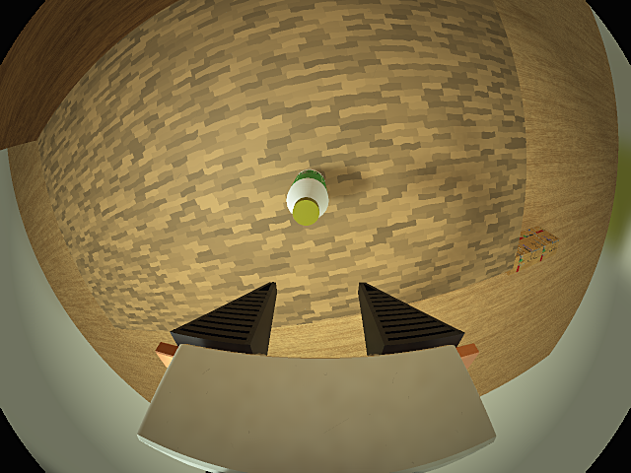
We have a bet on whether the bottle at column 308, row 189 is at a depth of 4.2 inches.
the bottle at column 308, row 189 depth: 10.6 inches
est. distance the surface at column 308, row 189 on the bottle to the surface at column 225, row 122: 9.3 inches
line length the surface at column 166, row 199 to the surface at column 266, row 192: 9.3 inches
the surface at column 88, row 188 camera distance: 15.2 inches
